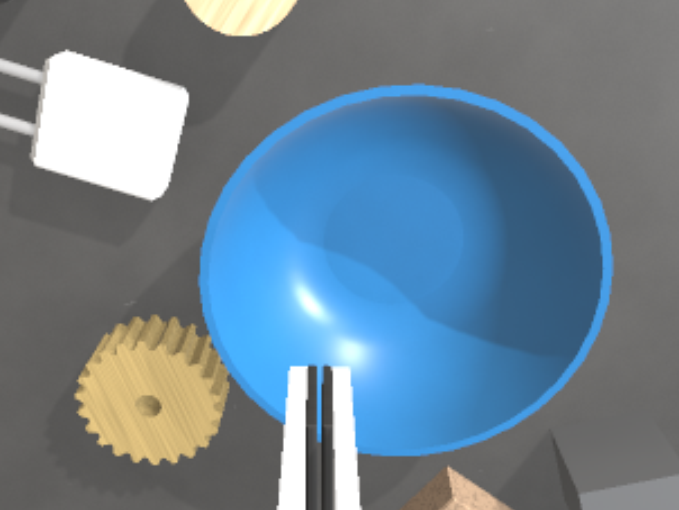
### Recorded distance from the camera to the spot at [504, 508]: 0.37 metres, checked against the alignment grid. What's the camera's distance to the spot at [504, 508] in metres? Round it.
0.37

